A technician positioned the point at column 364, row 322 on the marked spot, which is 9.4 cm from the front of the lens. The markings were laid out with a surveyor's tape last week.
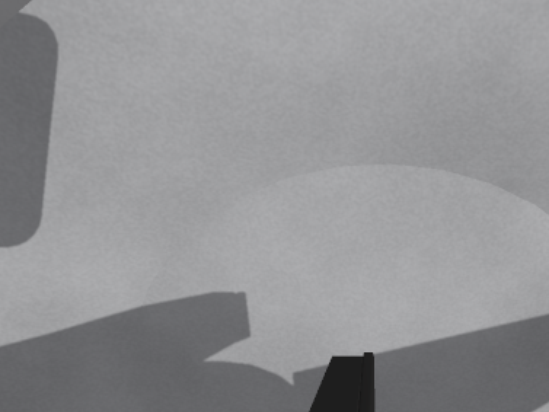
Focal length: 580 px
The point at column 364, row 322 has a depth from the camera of 9.4 cm.
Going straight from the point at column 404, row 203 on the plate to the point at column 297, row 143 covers 1.8 cm.
